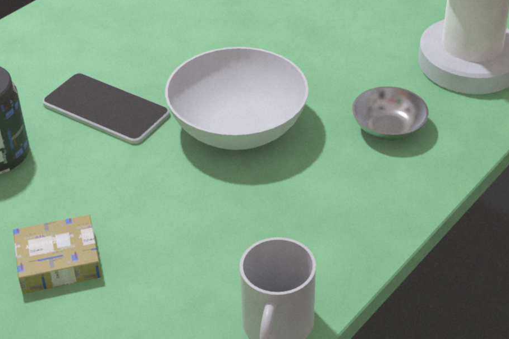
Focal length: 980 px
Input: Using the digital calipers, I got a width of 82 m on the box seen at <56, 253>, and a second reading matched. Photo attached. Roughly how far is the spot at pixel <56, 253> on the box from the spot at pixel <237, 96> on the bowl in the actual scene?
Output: About 344 mm apart.
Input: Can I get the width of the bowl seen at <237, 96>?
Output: 174 mm wide.
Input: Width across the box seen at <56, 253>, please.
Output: Roughly 82 mm. The 82 m figure must have the wrong number or unit.
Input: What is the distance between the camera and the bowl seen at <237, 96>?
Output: It's about 1282 mm away.
